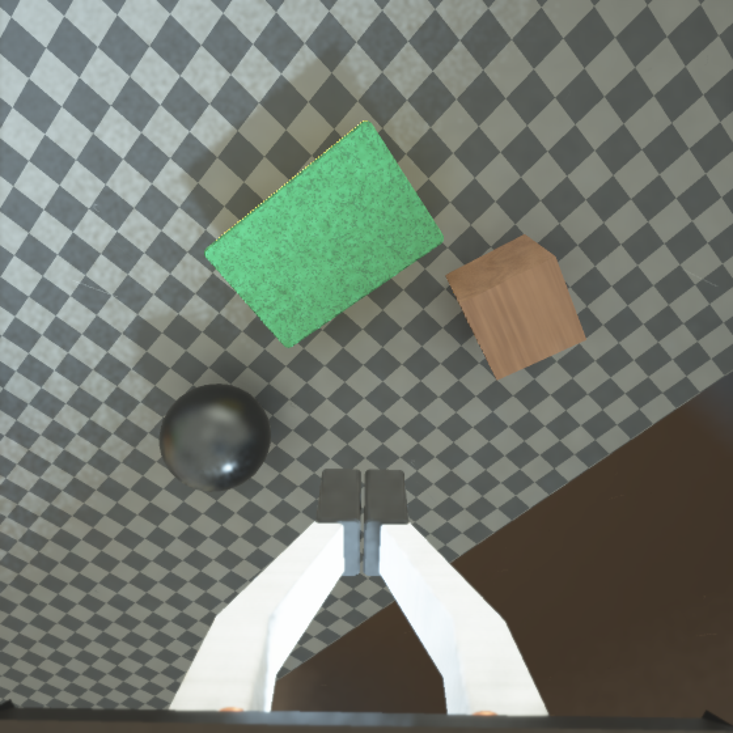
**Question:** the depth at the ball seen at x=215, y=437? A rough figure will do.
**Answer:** approximately 27 cm

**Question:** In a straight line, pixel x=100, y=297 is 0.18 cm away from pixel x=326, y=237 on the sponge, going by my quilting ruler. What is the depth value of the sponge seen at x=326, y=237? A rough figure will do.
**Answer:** approximately 25 cm

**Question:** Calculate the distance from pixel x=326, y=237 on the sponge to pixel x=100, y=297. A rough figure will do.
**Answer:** That 0.18 cm doesn't fit this picture. I'd estimate 15 cm.

